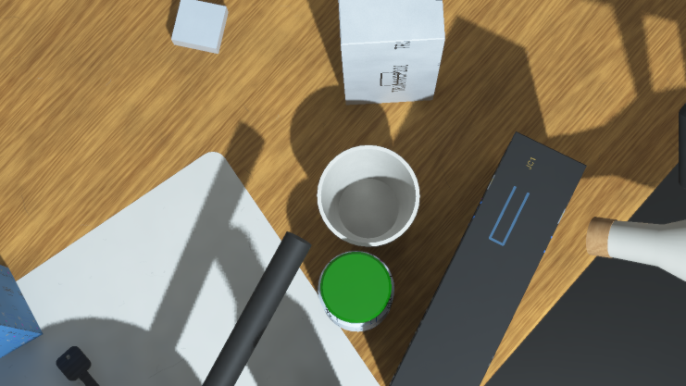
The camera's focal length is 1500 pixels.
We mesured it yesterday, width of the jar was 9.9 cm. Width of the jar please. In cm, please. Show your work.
Physical size = 9.9 cm (as stated)
So the width is 9.9 cm.
